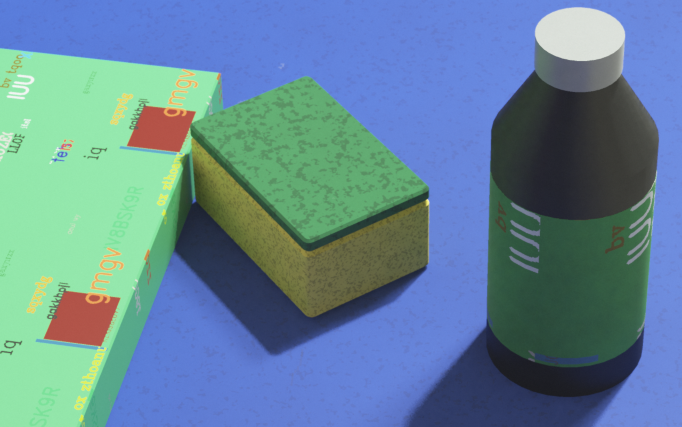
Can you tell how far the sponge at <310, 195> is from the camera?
948 millimeters.
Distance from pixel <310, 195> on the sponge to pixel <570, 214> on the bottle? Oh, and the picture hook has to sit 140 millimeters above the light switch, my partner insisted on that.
122 millimeters.
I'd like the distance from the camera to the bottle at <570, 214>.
864 millimeters.
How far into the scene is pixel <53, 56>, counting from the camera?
1039 millimeters.
